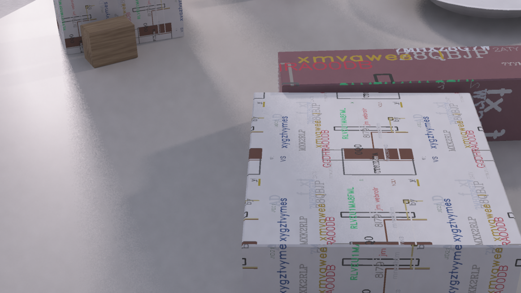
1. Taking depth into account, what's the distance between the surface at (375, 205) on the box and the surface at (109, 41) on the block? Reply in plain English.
approx 0.283 m
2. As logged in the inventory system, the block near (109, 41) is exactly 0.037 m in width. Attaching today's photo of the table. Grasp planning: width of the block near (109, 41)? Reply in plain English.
0.037 m
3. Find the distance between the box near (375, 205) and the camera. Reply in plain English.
That's 0.395 m.
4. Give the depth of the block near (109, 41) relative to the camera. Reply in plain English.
The depth is 0.59 m.
